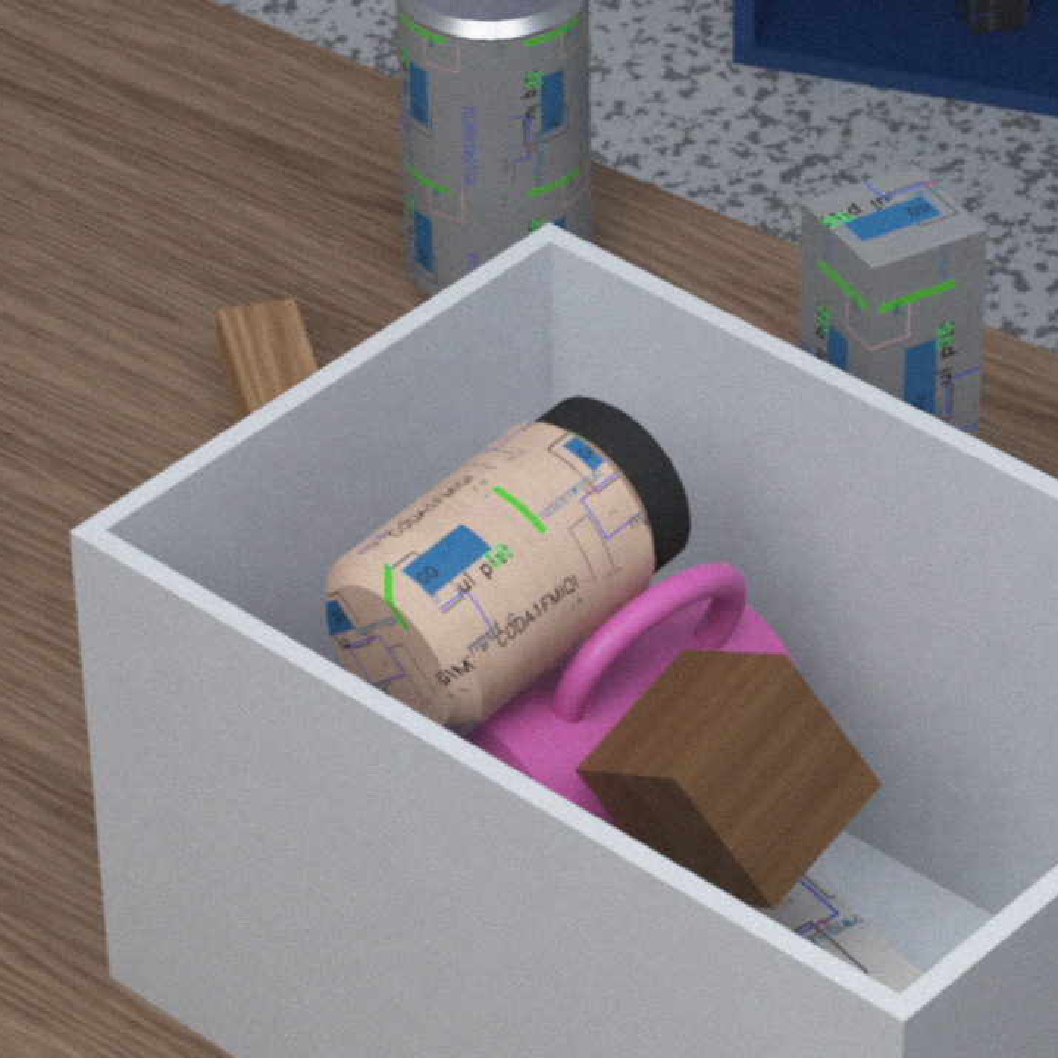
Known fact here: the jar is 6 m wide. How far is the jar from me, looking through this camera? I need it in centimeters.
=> approx. 144 cm
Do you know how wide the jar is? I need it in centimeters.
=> 6 m can't be right. It looks like about 6 cm.
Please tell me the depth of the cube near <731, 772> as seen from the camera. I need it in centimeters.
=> approx. 143 cm
